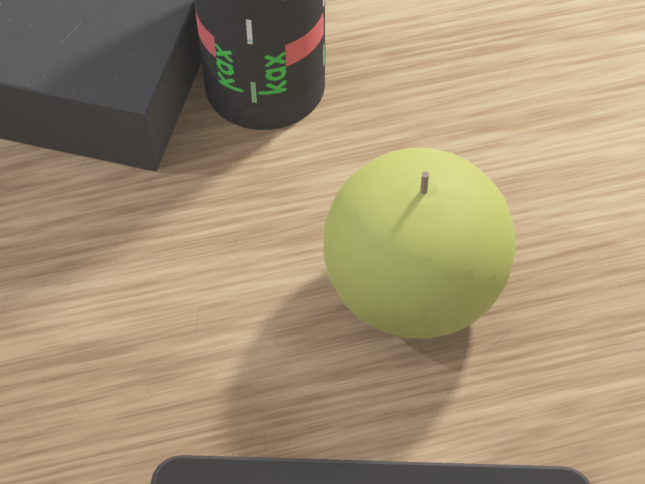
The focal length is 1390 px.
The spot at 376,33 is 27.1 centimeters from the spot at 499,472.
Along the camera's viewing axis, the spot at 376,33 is 76.5 centimeters out.
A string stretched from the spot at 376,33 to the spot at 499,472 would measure 27.1 centimeters.
